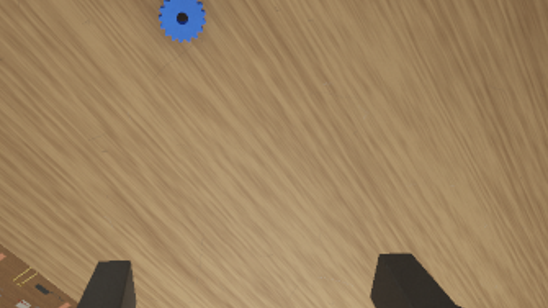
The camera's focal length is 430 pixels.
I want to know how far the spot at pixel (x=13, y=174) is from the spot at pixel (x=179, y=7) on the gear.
Somewhere around 7.9 inches.
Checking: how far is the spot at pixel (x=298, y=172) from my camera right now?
The camera is 15.3 inches from the spot at pixel (x=298, y=172).
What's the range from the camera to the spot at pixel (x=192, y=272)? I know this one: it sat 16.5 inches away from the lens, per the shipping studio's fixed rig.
It's 16.5 inches.
